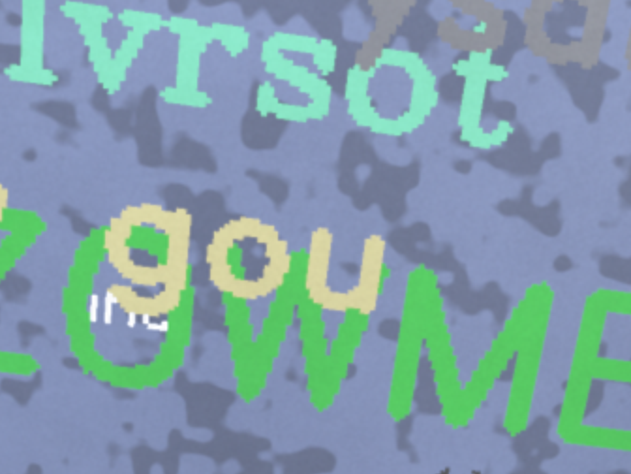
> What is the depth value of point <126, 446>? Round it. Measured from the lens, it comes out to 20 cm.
20 cm.
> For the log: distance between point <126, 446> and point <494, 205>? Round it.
7 cm.
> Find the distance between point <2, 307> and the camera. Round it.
19 cm.
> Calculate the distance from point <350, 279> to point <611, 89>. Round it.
5 cm.
